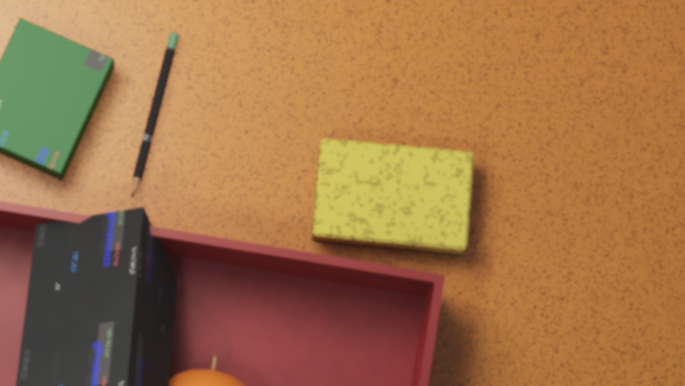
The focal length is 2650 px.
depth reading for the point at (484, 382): 6 ft
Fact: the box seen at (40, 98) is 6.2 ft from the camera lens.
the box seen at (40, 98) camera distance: 6.2 ft
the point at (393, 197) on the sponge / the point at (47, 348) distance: 0.9 ft
